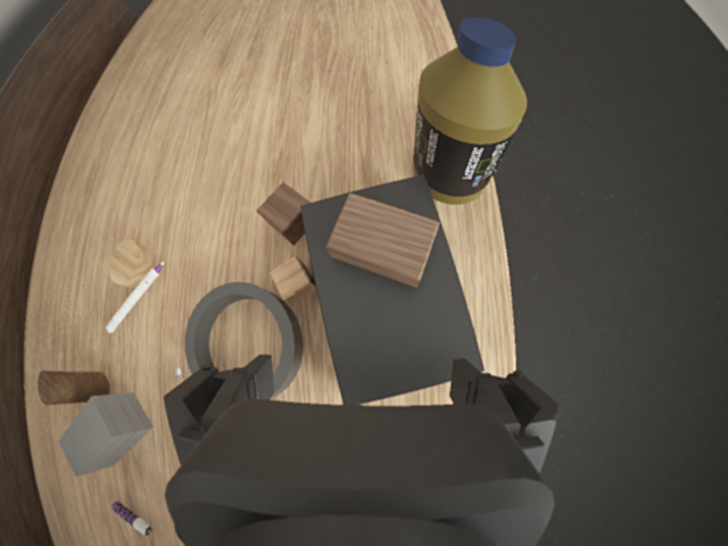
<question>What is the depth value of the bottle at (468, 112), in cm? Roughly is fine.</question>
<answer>15</answer>
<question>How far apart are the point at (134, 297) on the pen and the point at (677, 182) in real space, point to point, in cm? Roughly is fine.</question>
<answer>195</answer>
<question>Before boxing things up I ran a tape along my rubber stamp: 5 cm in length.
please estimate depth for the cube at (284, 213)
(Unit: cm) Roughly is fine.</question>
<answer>23</answer>
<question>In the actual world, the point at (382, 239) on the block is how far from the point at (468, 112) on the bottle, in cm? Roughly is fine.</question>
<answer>9</answer>
